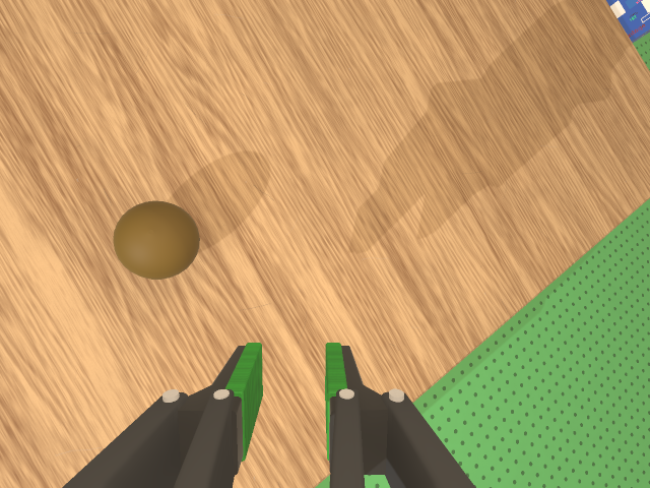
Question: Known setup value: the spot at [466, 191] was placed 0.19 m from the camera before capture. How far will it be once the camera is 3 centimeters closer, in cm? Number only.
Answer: 16

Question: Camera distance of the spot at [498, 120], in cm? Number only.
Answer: 20.5

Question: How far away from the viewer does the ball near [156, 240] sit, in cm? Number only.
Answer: 11.7

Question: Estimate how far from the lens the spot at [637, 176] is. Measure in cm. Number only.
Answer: 23

